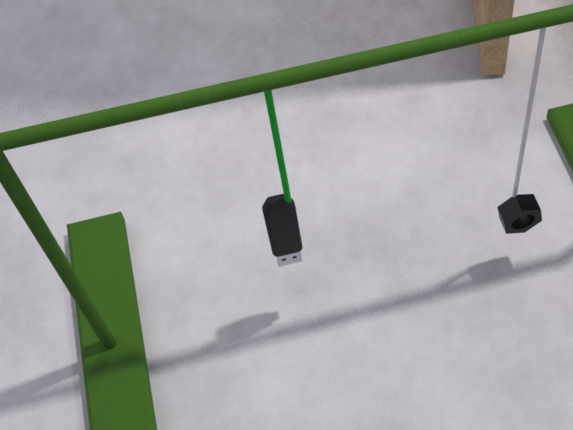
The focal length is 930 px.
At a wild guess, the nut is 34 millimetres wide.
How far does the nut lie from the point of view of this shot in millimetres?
456 millimetres
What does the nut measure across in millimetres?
20 millimetres
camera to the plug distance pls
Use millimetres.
423 millimetres
